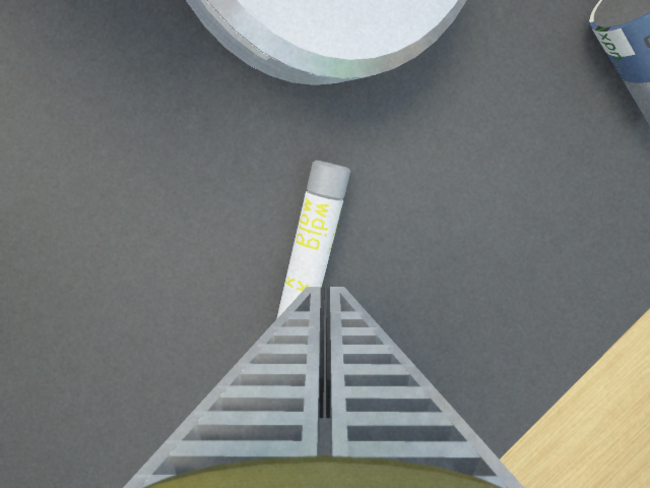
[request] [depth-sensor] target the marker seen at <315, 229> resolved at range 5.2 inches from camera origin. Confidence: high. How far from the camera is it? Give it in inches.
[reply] 5.2 inches.
